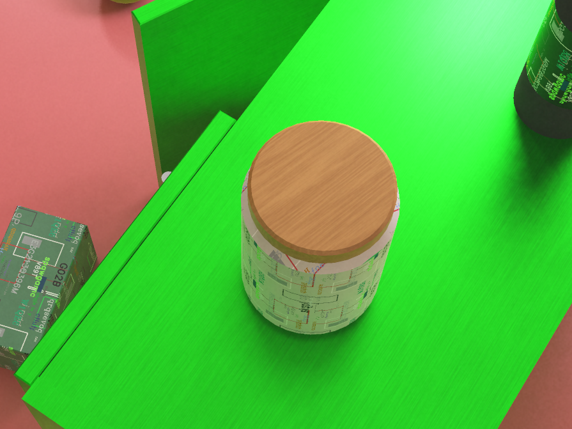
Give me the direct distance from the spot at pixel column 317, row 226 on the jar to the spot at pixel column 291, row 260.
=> 2.5 centimetres
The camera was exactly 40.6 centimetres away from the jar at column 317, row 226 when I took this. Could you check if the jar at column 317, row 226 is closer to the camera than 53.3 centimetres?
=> yes
